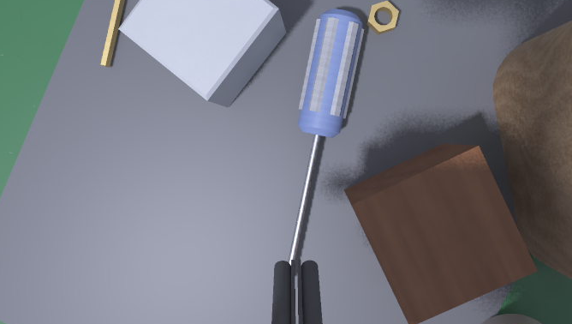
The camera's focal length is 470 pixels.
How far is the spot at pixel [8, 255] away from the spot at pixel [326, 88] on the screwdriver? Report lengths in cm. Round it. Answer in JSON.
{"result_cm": 18}
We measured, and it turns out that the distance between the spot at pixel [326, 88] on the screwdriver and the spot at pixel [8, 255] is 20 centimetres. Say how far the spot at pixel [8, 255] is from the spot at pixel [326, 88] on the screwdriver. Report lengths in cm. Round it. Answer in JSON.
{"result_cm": 20}
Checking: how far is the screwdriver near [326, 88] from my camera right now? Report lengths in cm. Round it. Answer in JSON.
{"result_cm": 23}
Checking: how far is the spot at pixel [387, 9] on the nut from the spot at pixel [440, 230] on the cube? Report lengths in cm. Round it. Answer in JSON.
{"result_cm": 12}
